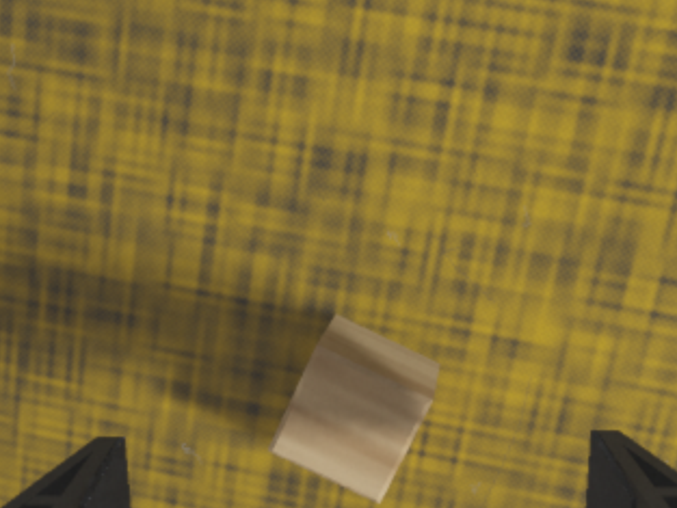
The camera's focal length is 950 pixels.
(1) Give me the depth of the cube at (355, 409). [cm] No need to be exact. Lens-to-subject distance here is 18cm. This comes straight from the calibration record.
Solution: 18cm.
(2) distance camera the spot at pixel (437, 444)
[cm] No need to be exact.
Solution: About 20cm.
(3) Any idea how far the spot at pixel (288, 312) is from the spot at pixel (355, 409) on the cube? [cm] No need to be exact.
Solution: About 3cm.
